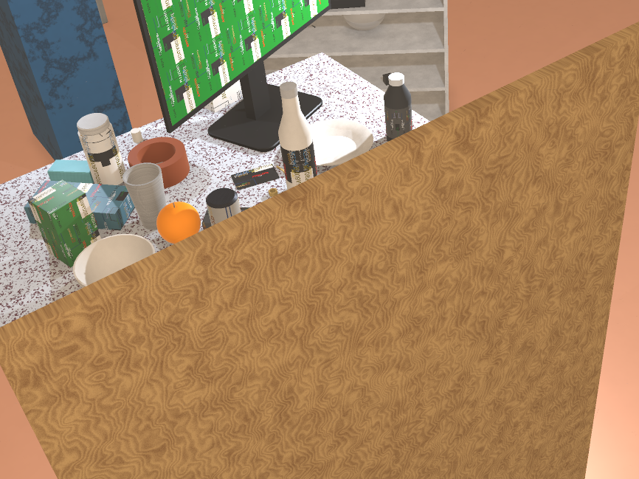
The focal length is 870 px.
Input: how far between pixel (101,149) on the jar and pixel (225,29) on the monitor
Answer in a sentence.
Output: The distance from pixel (101,149) on the jar to pixel (225,29) on the monitor is 1.1 ft.
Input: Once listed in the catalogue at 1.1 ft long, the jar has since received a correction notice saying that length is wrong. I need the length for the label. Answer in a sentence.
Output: Along its longest axis, the jar measures 0.5 ft.
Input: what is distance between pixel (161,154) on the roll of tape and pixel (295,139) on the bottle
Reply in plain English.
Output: Straight-line distance, pixel (161,154) on the roll of tape to pixel (295,139) on the bottle: 1.2 ft.
